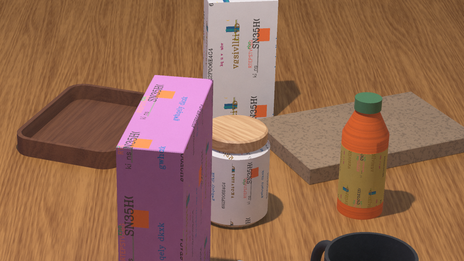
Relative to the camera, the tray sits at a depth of 1.49 meters.
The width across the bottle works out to 0.05 meters.
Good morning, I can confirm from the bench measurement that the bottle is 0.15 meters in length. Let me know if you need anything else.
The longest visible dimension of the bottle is 0.15 meters.
